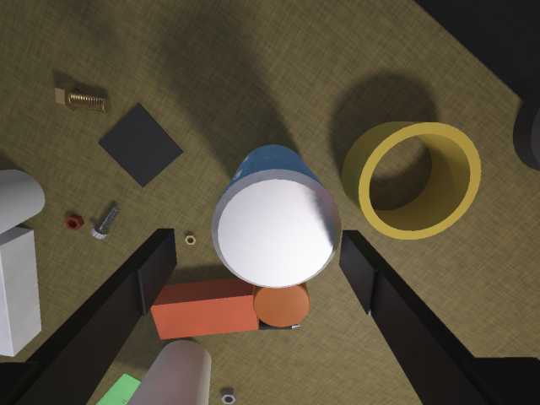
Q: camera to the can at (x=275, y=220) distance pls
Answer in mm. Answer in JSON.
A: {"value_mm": 125}
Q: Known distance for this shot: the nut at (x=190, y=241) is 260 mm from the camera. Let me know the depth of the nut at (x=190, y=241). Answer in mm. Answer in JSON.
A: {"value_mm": 260}
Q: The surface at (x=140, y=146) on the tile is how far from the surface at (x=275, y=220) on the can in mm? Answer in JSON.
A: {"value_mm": 169}
